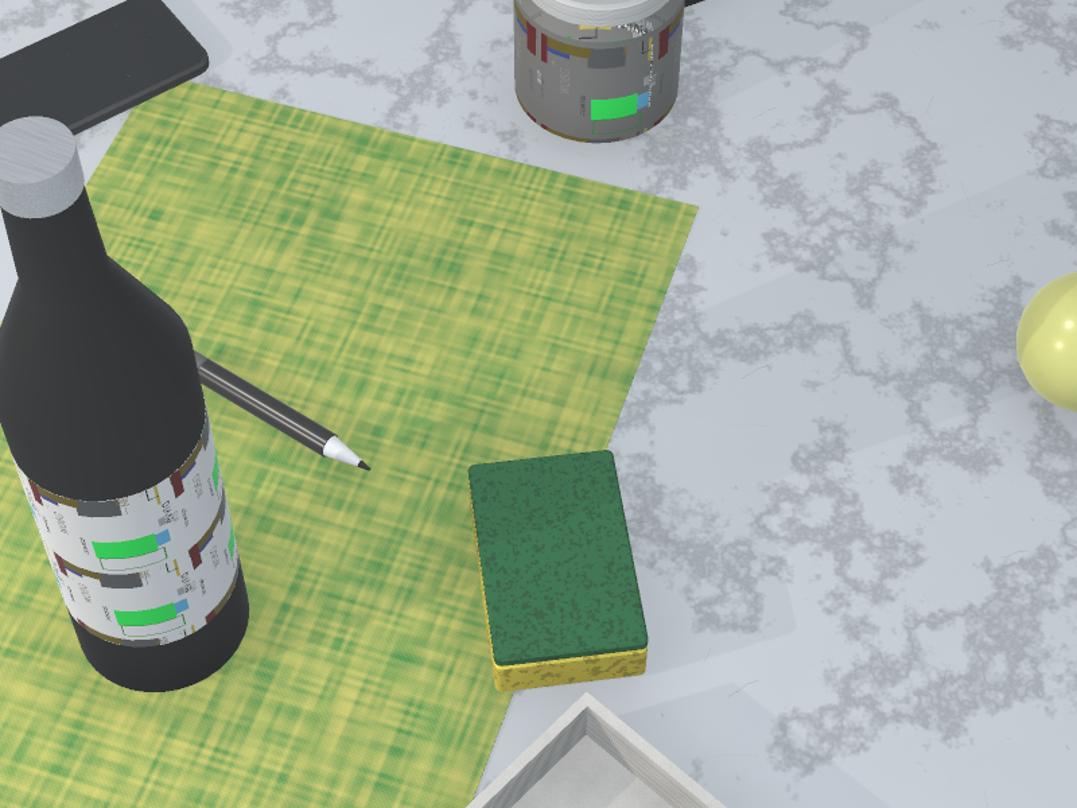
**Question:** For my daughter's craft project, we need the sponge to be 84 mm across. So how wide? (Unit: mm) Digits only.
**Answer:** 66

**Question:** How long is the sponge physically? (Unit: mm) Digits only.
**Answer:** 105

